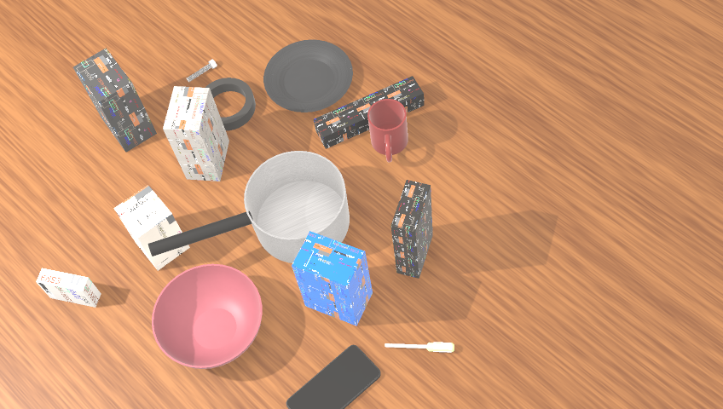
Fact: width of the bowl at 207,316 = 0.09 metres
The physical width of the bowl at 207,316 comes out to 0.09 metres.
